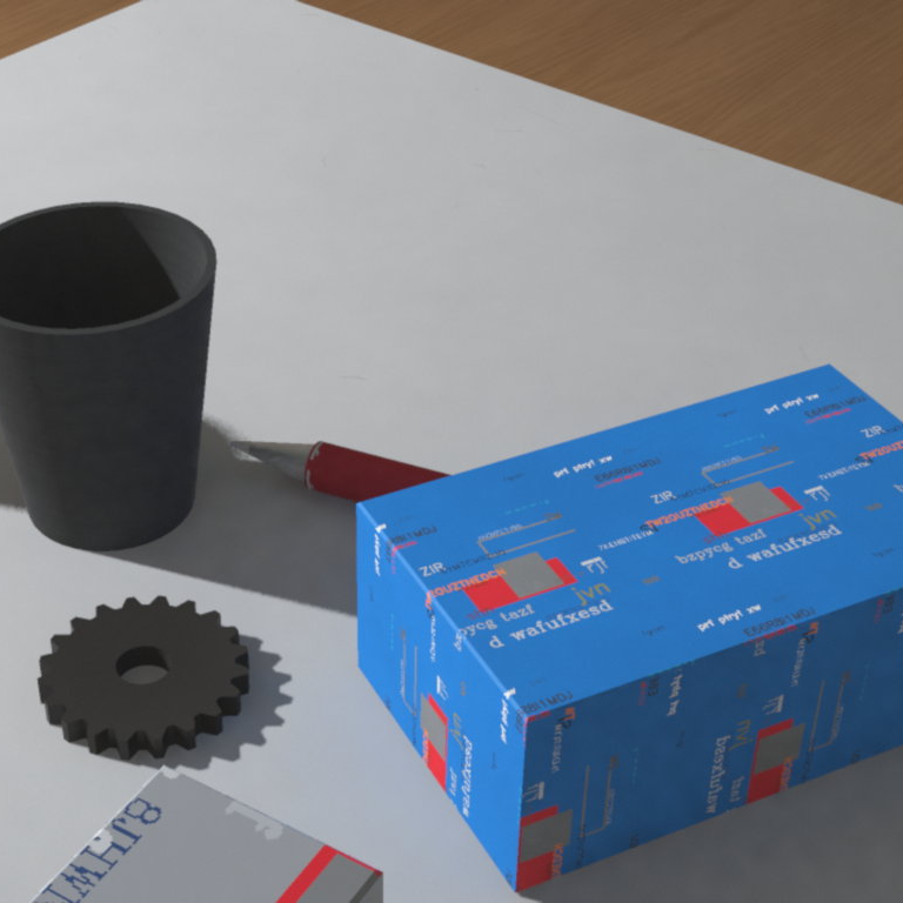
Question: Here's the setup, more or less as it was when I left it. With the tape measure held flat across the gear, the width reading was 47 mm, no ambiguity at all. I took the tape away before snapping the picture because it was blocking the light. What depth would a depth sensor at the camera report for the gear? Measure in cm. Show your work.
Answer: Actual size ≈ 4.7 cm (given)
Opposite edges: (38, 682), (248, 674)
Size in the image = √((248 - 38)² + (682 - 674)²) = 210 px
Focal length ≈ 1810 px
Depth = focal length × actual size / size in the image = 1810 × 4.7 / 210 = 40.5 cm
